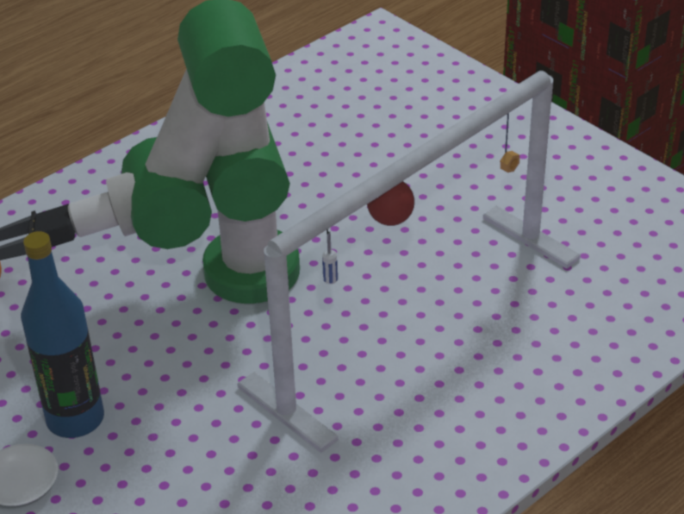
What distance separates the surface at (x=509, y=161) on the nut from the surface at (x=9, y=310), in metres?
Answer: roughly 0.73 m
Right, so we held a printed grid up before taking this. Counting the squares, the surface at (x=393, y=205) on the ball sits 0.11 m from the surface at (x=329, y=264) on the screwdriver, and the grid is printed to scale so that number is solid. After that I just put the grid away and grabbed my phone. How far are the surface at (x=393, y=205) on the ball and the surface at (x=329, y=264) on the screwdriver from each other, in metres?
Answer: 0.11 m
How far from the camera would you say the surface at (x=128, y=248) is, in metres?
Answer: roughly 2.15 m
